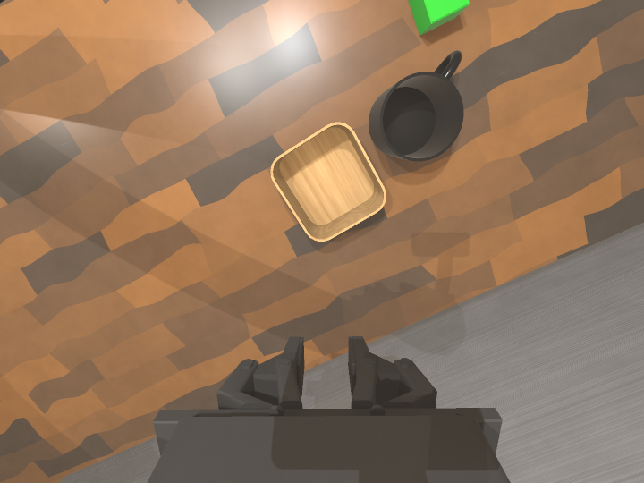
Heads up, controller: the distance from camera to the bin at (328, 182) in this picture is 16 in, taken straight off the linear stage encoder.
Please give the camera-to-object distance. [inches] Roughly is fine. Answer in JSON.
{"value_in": 16}
